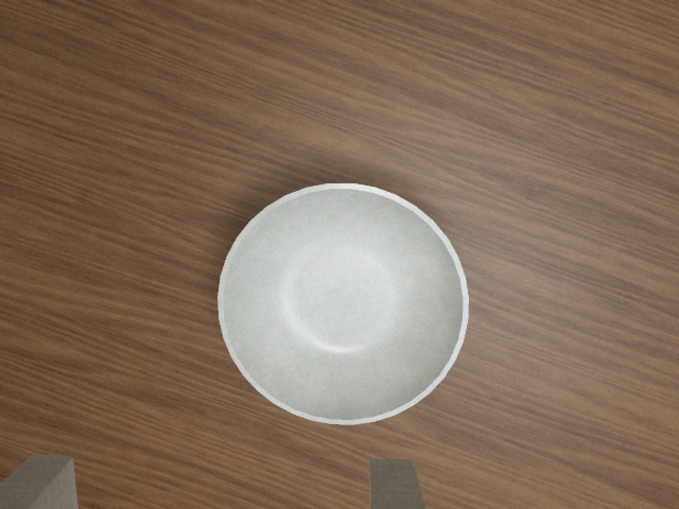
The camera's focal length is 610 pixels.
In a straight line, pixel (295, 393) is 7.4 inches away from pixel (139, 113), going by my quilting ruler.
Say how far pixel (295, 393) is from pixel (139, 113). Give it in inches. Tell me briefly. 7.4 inches
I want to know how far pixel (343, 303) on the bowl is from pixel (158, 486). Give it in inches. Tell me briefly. It comes to 7 inches.
